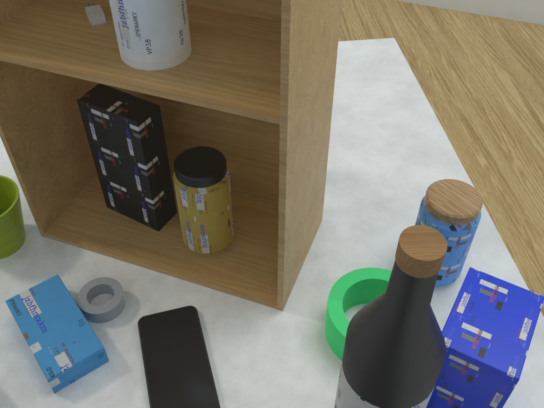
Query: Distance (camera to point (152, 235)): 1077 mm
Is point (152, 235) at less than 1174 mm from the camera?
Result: Yes
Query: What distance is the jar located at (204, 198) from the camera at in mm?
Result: 941
